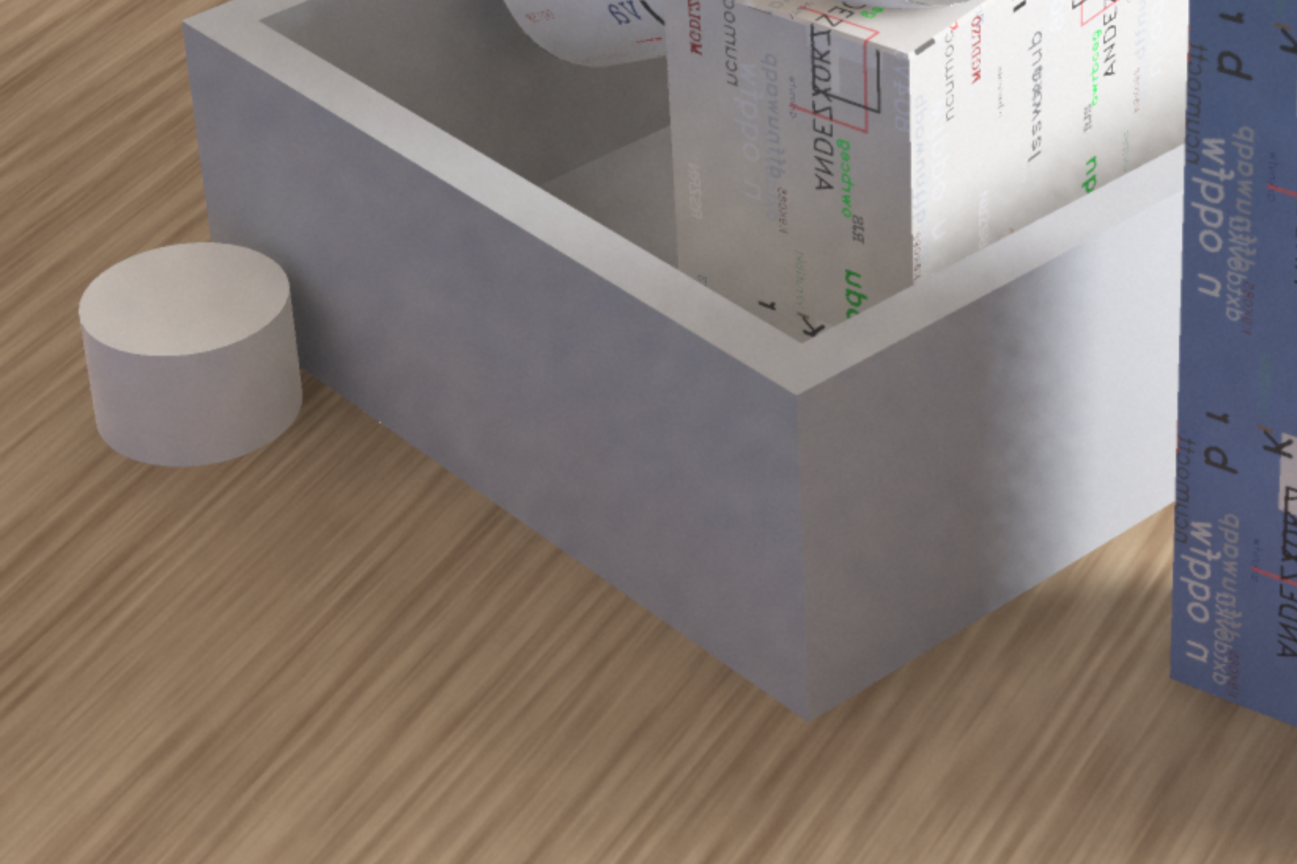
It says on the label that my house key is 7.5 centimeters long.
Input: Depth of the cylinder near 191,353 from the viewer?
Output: 72.9 centimeters.
